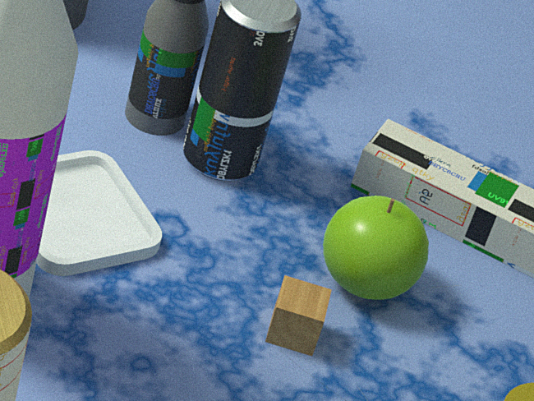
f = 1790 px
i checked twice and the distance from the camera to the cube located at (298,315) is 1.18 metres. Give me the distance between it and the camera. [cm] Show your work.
Distance from the camera = 118.0 cm, as given
There's nothing to calculate: the depth is 118.0 cm.
